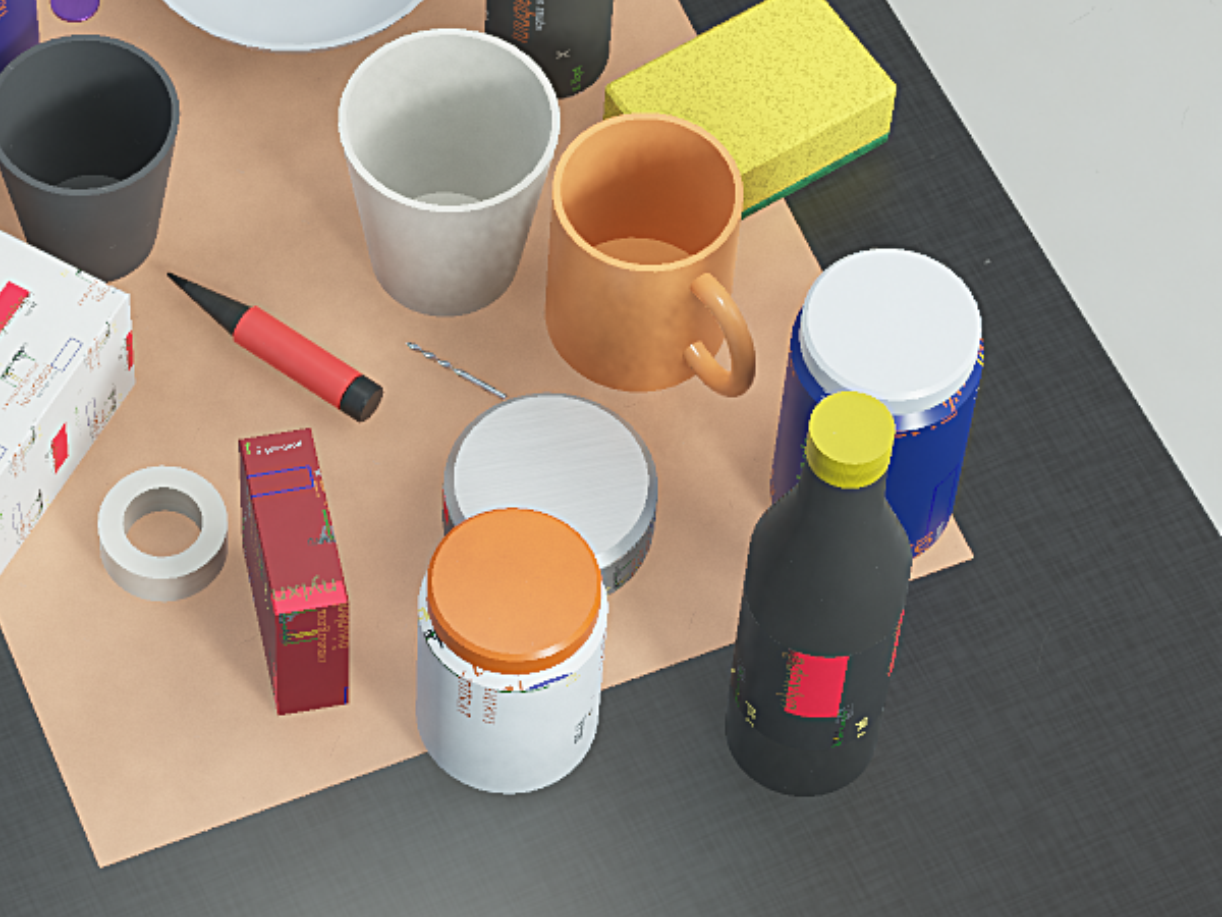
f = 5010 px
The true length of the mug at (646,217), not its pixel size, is 11cm.
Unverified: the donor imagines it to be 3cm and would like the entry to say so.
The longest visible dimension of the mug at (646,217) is 11cm.
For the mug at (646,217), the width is 7cm.
